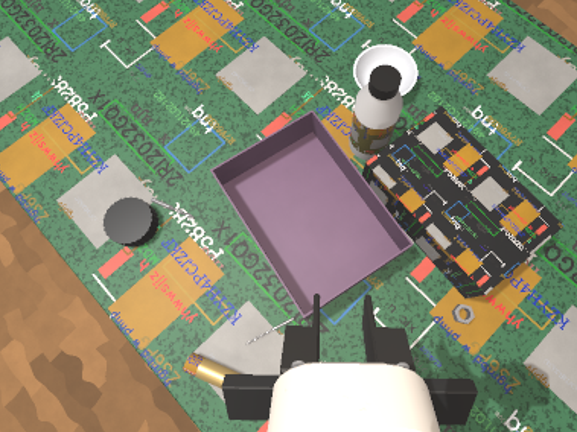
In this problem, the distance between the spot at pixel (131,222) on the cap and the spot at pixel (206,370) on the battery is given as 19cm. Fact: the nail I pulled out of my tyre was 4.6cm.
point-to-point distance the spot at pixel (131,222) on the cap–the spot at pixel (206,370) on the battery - 19cm
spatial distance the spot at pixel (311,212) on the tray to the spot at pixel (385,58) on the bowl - 24cm
